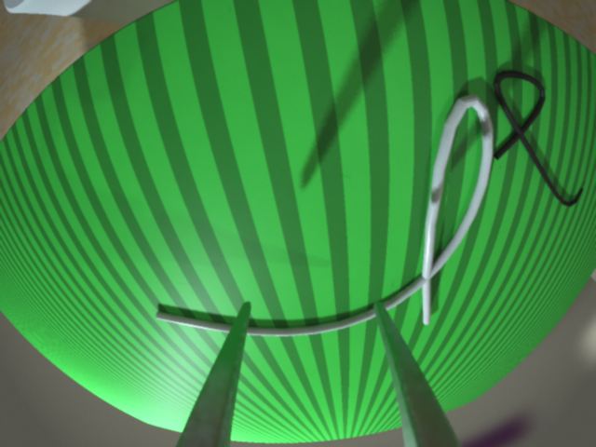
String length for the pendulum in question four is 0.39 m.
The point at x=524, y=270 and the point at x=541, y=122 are 0.146 m apart.
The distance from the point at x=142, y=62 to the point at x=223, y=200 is 0.079 m.
